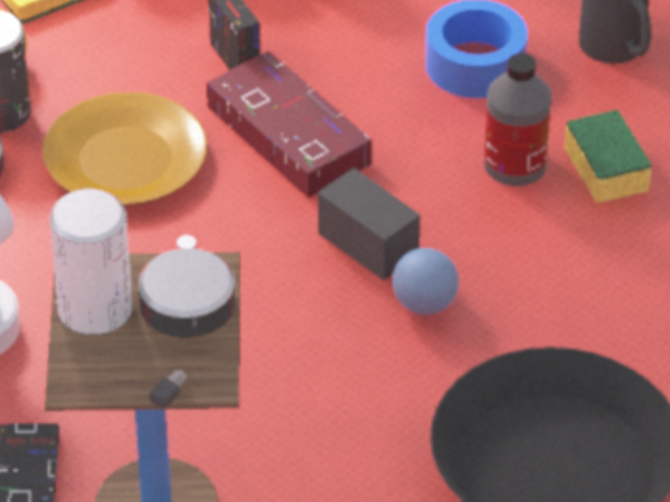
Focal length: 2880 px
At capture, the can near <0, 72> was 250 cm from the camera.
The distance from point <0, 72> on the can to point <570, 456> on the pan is 61 cm.
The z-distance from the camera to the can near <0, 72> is 250 cm.
